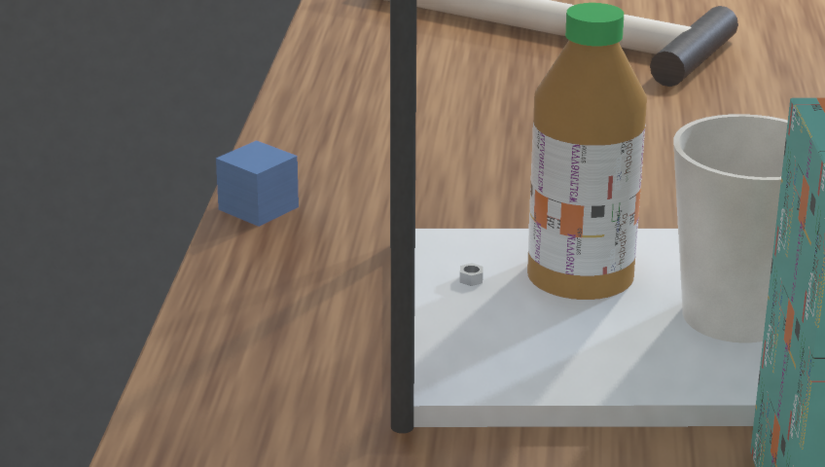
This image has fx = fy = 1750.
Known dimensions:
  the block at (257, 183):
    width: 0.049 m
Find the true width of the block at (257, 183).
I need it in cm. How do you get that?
Physical size = 4.9 cm (your figure)
Answer: 4.9 cm
